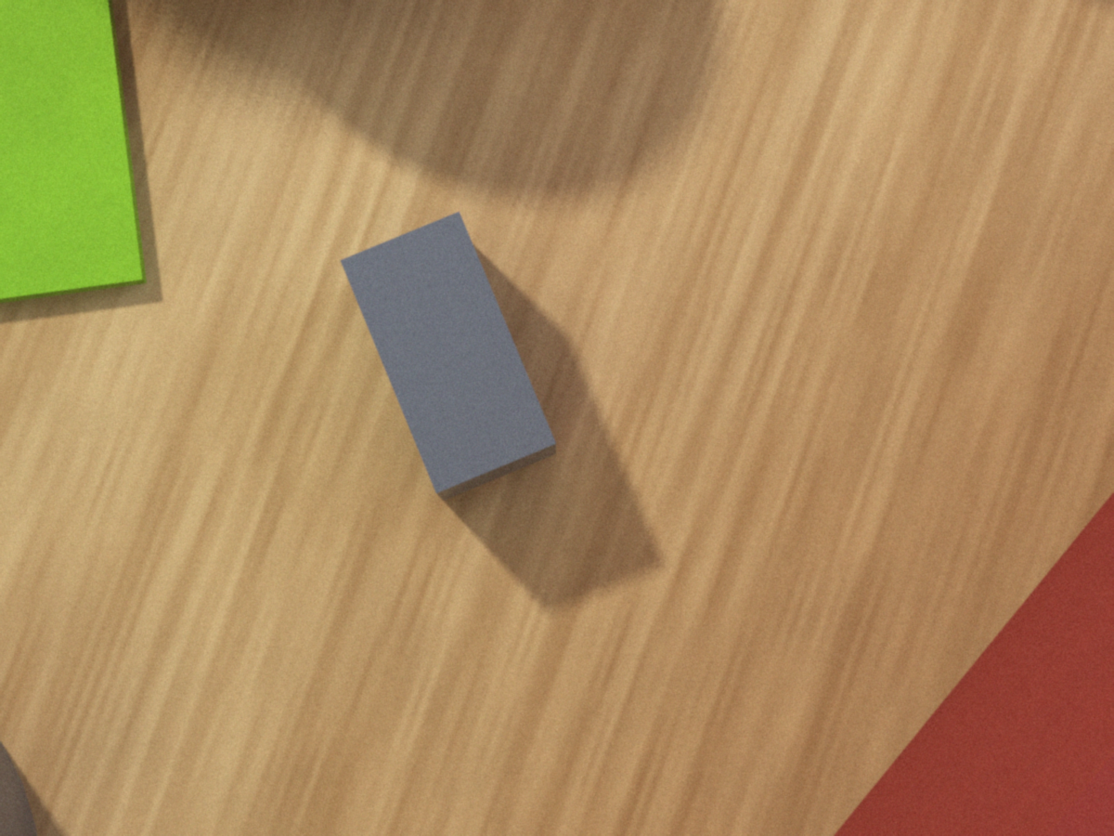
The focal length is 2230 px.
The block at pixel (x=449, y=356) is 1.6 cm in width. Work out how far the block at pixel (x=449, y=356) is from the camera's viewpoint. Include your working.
Actual size: about 1.6 cm, as given
Endpoints: (389, 381), (509, 332)
Size in the image = sqrt((509 - 389)^2 + (381 - 332)^2) = 130 px
Distance = focal length * actual size / size in the image = 2230 * 1.6 / 130 = 27.4 cm
